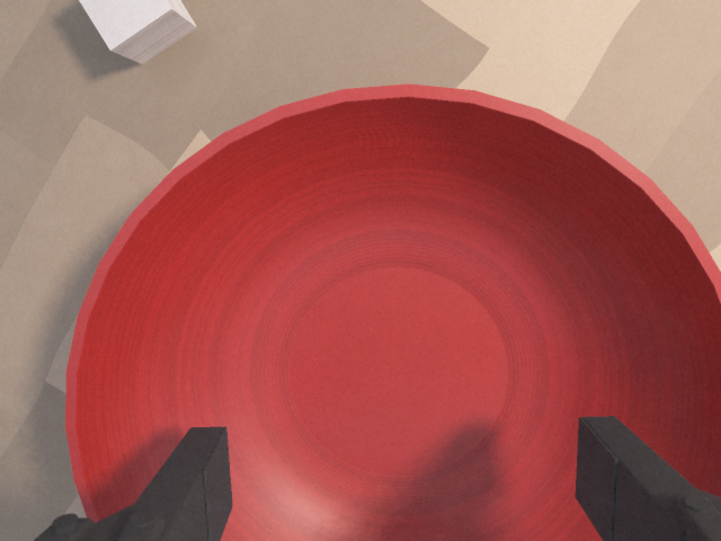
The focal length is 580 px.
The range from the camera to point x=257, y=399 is 20.9 centimeters.
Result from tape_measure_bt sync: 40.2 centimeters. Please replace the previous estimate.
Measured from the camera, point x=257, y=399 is 40.2 centimeters away.
